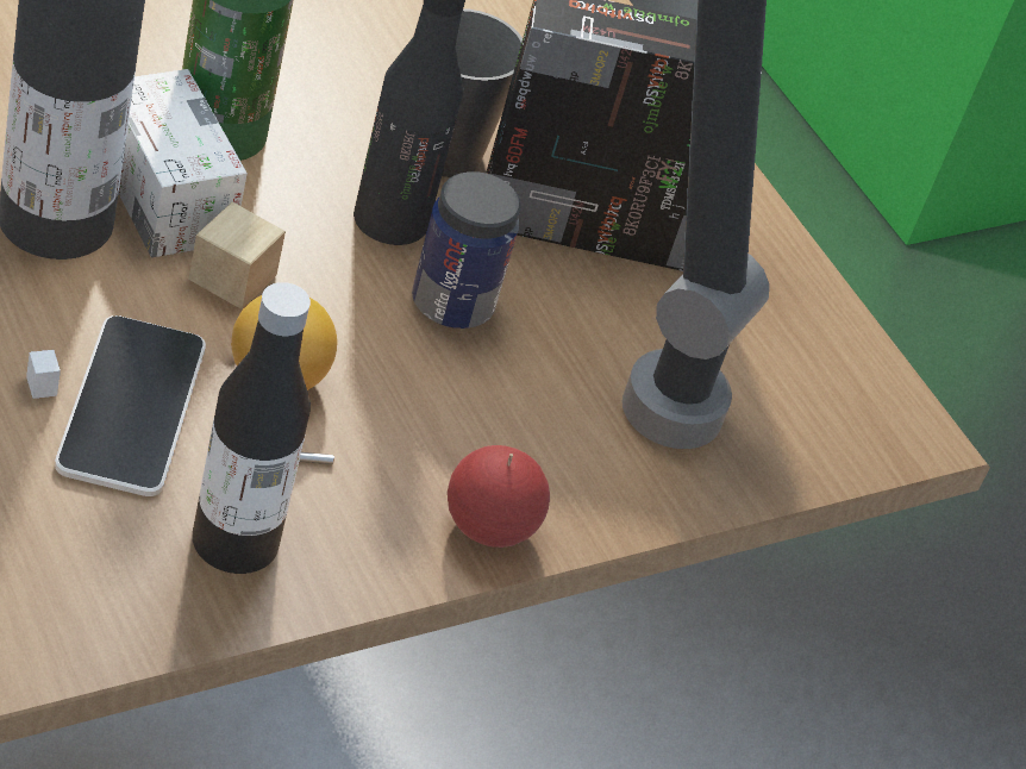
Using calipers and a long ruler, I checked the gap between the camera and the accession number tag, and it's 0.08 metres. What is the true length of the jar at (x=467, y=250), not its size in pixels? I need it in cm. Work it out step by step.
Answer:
Depth ≈ 185.4 cm
Opposite edges: (446, 325), (487, 174)
Size in the image = √((487 − 446)² + (325 − 174)²) = 156 px
Focal length ≈ 2500 px
Physical size = depth × size in the image ÷ focal length = 185.4 × 156 ÷ 2500 = 11.6 cm
